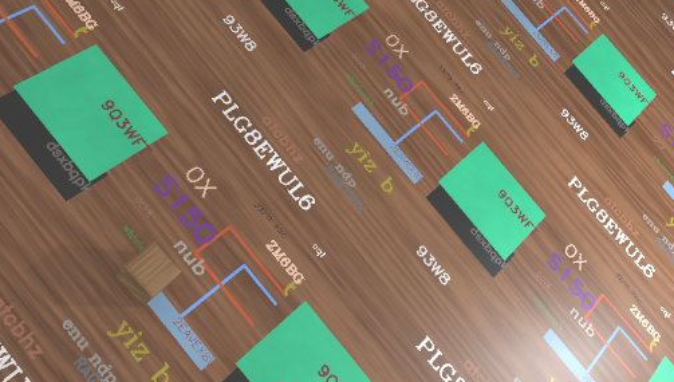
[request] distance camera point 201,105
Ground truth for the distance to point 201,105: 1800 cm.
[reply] 1800 cm can't be right. It looks like about 51.3 cm.
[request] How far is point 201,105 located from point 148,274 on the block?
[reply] 15.2 cm.
